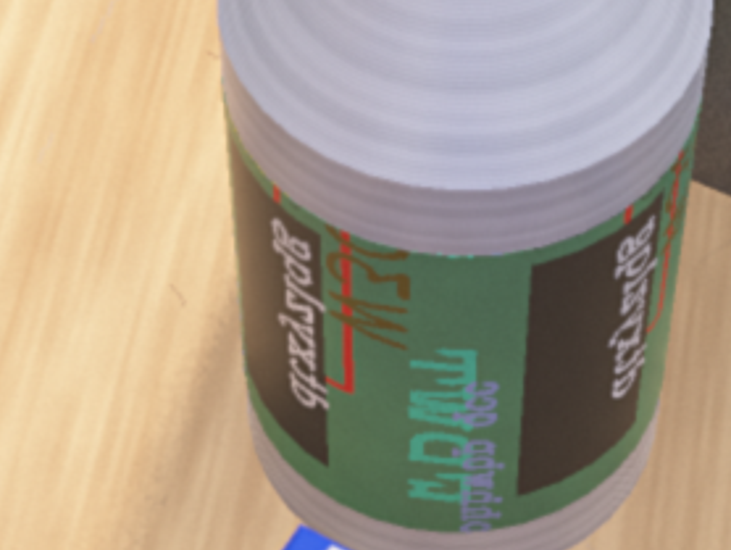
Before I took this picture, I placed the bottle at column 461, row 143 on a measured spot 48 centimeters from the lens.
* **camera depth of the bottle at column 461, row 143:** 48 centimeters
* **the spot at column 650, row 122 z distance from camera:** 49 centimeters
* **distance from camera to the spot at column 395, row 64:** 47.8 centimeters
